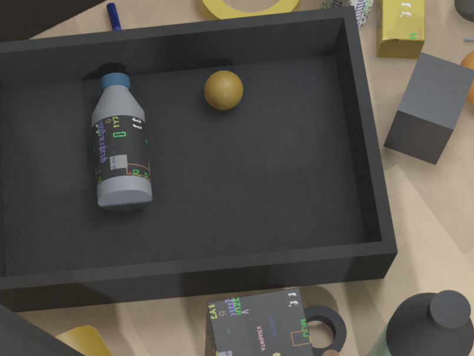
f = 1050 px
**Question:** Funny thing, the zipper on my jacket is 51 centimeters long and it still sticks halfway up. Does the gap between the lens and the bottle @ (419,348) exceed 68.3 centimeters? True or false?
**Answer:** true

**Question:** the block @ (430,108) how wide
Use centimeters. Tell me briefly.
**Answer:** I'd put it at 5.4 centimeters.

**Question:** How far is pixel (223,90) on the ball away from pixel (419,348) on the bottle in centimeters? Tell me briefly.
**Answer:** Close to 35.5 centimeters.

